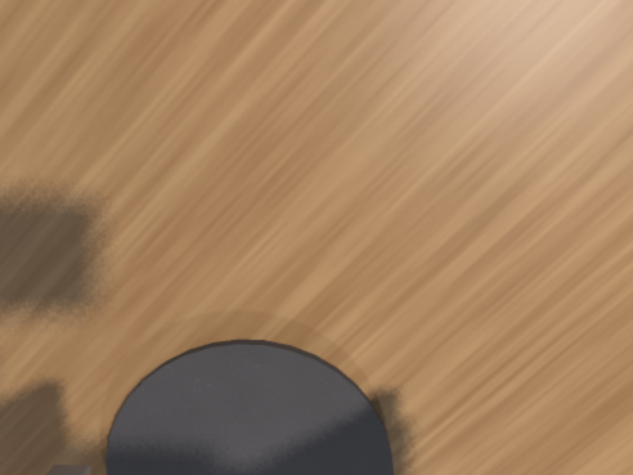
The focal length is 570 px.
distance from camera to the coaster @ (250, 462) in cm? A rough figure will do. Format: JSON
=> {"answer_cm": 18}
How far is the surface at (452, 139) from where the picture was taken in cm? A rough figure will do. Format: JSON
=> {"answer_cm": 16}
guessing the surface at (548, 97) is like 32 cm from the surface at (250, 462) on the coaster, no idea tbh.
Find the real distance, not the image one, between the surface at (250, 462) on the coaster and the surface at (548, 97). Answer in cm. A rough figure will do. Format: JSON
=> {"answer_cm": 14}
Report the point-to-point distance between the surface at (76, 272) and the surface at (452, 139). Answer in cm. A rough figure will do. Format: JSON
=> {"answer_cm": 12}
